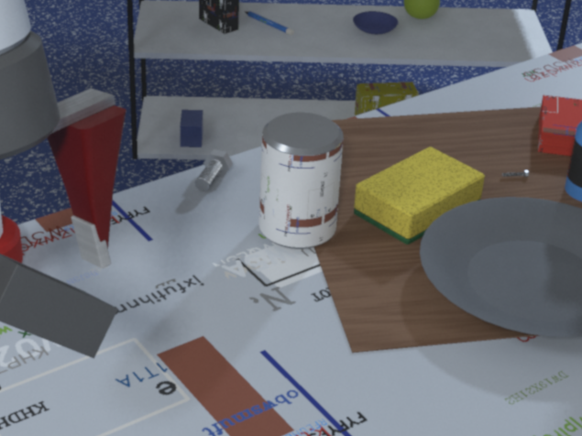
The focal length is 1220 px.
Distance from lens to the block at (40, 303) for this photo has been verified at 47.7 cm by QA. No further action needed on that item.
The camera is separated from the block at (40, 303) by 47.7 cm.
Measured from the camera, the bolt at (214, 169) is 93.8 cm away.
